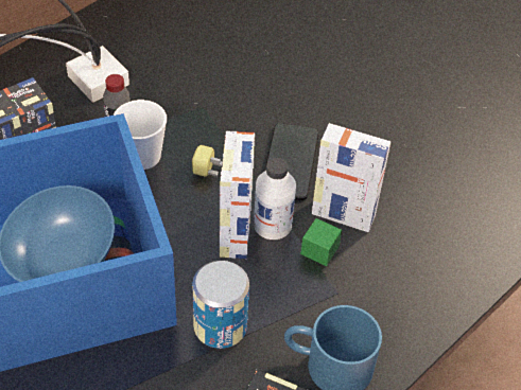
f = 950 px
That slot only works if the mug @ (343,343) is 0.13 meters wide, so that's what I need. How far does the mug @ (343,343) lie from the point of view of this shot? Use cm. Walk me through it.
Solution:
Physical size ≈ 11.2 cm
Edge pixels: (309, 371), (377, 322)
Apparent size = √((377 − 309)² + (371 − 322)²) = 84 px
Distance from the camera = focal length × physical size / apparent size = 950 × 11.2 / 84 = 126.7 cm
